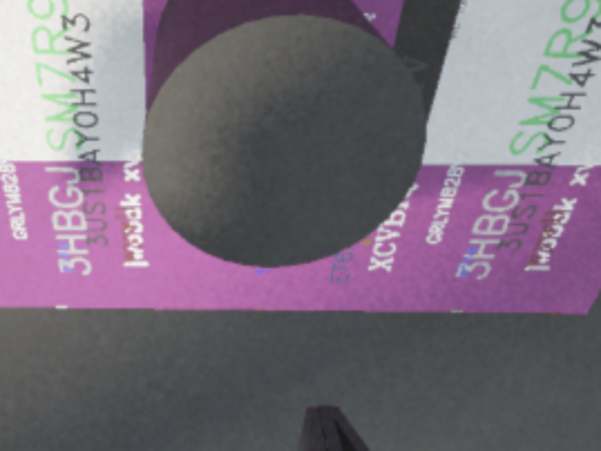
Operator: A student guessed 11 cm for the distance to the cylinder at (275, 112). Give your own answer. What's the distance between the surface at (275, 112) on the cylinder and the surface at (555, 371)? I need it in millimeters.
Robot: 213mm.
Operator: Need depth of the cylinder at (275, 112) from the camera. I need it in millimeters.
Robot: 92mm.
